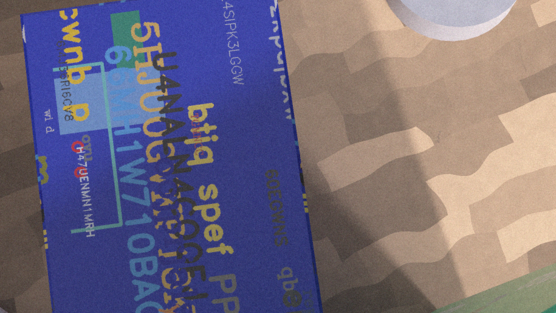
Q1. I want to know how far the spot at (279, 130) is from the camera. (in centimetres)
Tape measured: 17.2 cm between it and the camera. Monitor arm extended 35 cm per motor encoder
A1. 17.2 cm

